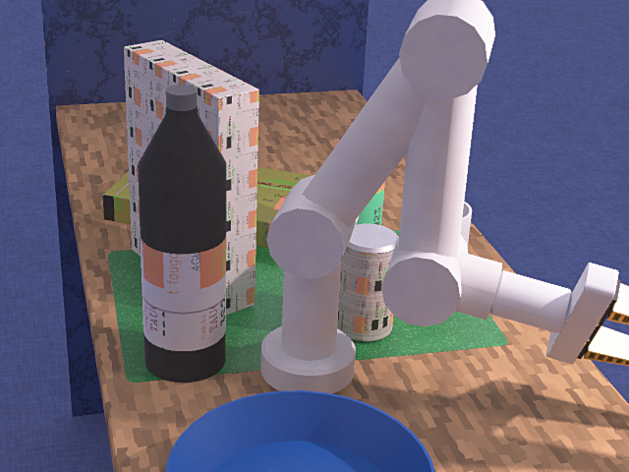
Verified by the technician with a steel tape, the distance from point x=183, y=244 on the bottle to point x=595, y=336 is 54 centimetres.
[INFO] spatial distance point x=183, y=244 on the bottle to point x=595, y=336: 54 centimetres
